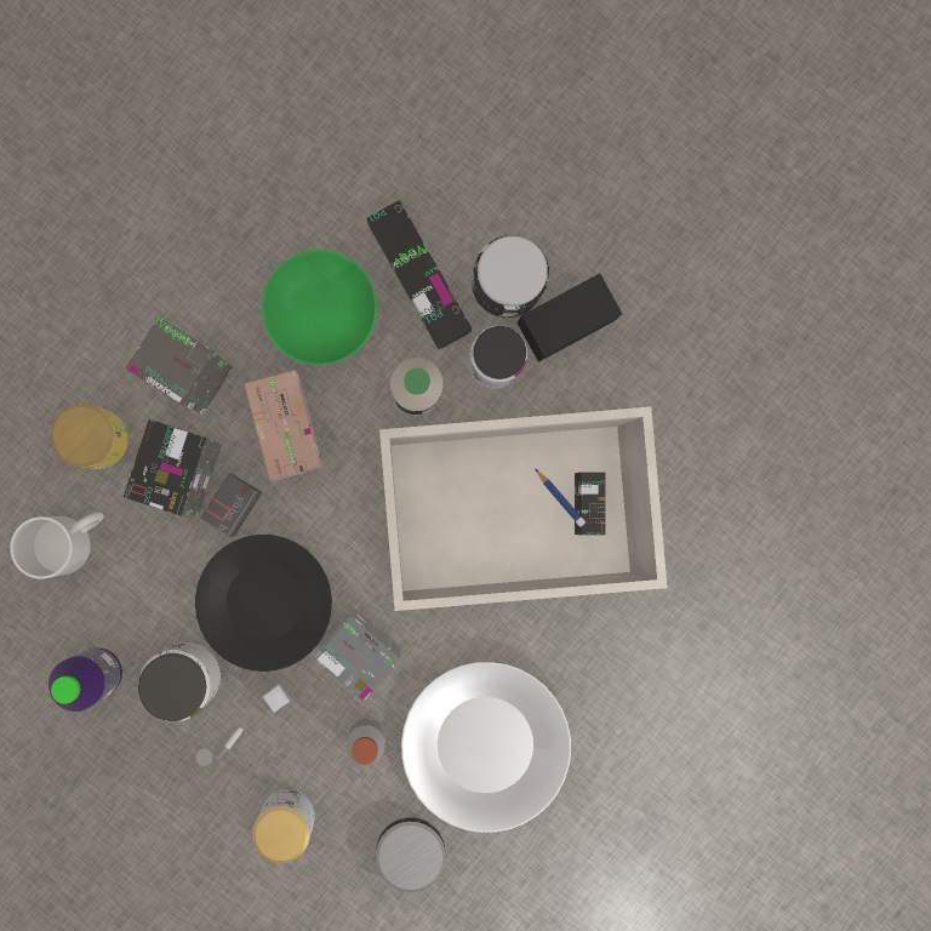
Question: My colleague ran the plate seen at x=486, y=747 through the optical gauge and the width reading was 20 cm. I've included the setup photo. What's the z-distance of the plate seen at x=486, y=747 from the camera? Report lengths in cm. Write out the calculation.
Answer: True size ≈ 20.0 cm (your figure)
Opposite edges: (426, 687), (545, 806)
Size in pixels = sqrt((545 - 426)^2 + (806 - 687)^2) = 168 px
Focal length ≈ 1640 px
Distance = focal length * true size / size in pixels = 1640 * 20.0 / 168 = 195.2 cm
